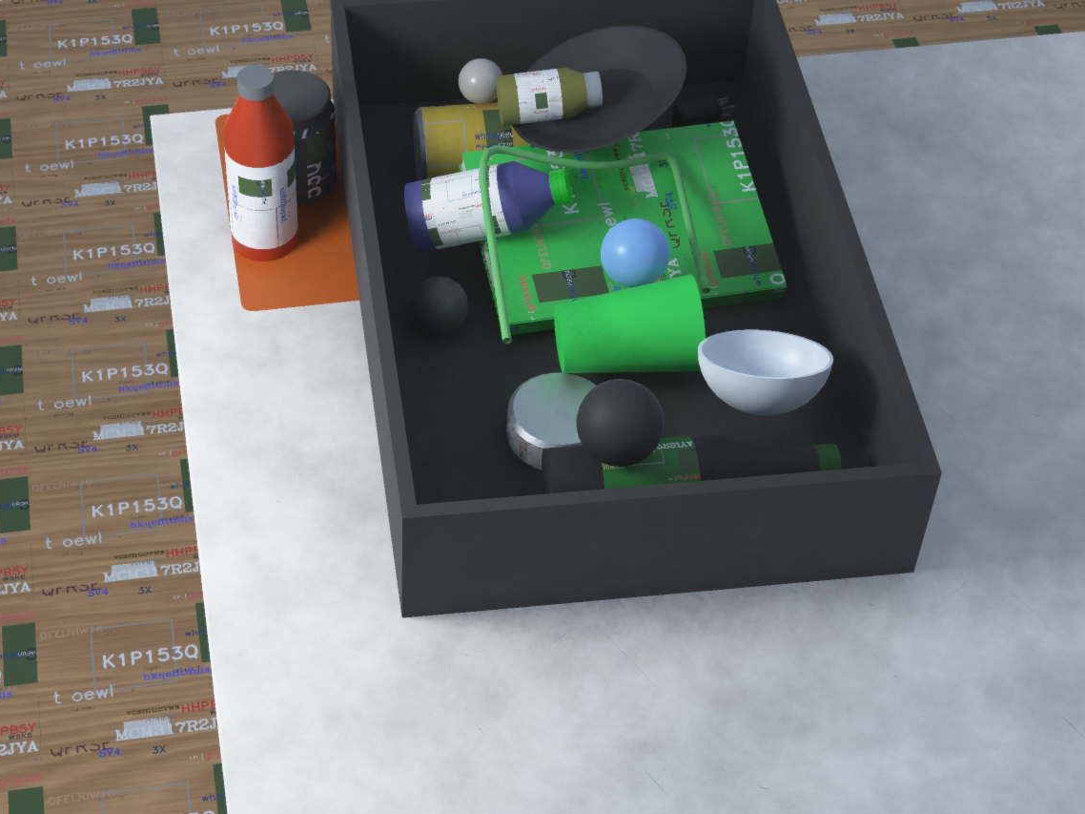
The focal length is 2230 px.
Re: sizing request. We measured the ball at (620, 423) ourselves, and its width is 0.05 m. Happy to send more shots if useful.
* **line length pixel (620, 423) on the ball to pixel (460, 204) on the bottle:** 0.22 m
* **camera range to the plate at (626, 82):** 1.52 m
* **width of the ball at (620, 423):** 0.05 m
